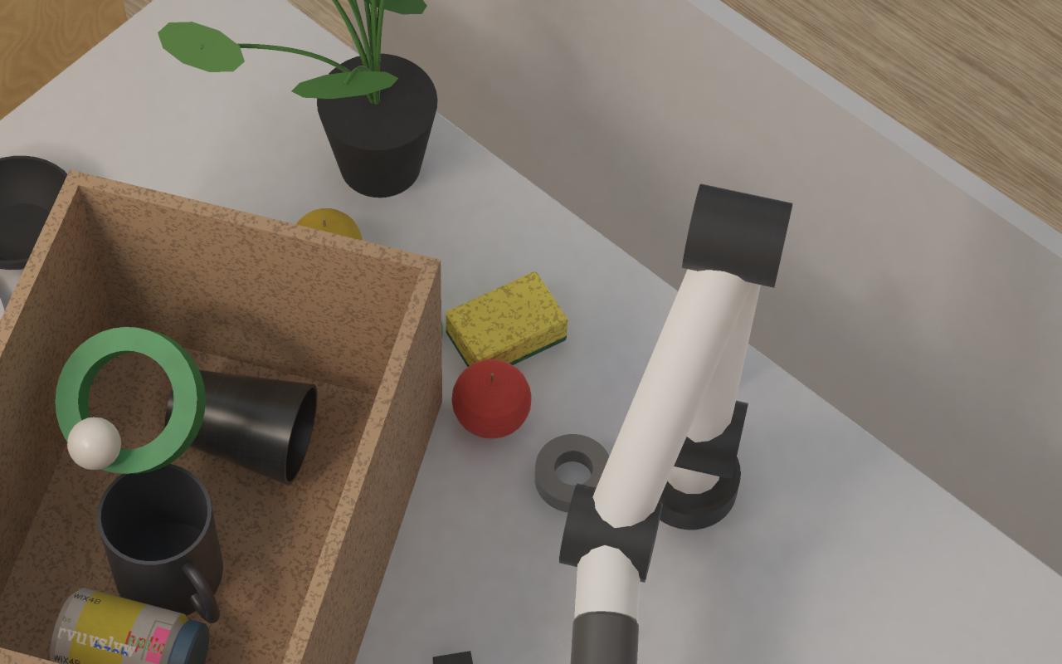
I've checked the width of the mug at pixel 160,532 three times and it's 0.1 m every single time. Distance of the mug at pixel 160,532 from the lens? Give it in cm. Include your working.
True size = 10.0 cm (given)
Edges: (108, 560), (217, 538)
Size in pixels = √((217 - 108)² + (560 - 538)²) = 111 px
Focal length ≈ 2270 px
Depth = focal length · true size / size in pixels = 2270 · 10.0 / 111 = 204.5 cm
